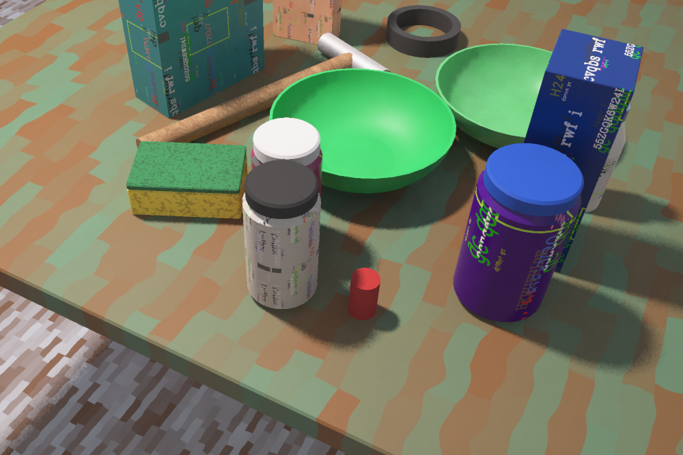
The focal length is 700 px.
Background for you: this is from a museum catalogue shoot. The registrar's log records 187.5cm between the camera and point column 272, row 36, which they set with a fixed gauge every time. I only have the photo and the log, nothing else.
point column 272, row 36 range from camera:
187.5cm
